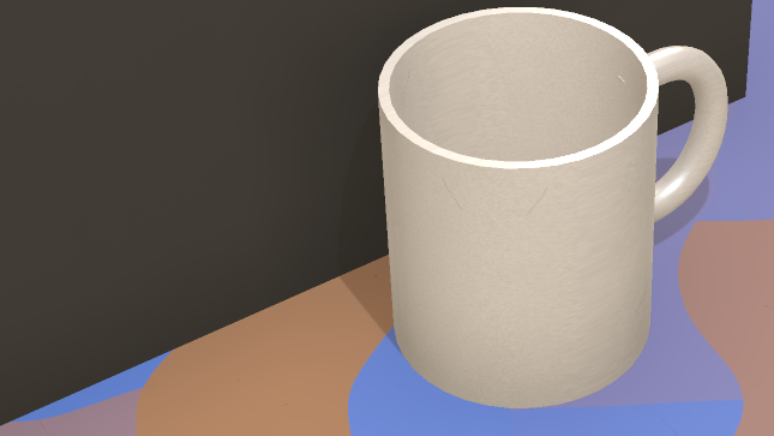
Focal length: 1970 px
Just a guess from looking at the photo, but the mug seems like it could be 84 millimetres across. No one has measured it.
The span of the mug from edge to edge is 79 millimetres.
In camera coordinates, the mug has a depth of 520 millimetres.
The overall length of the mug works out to 114 millimetres.
